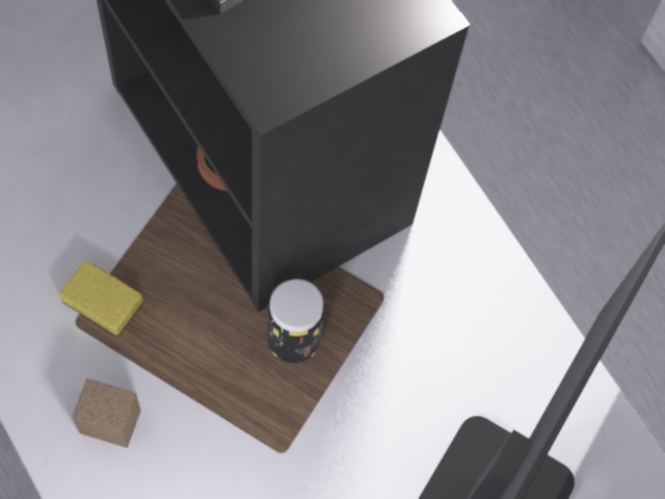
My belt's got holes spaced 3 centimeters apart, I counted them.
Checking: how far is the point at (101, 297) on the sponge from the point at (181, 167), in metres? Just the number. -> 0.23
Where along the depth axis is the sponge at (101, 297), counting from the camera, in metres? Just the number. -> 1.8
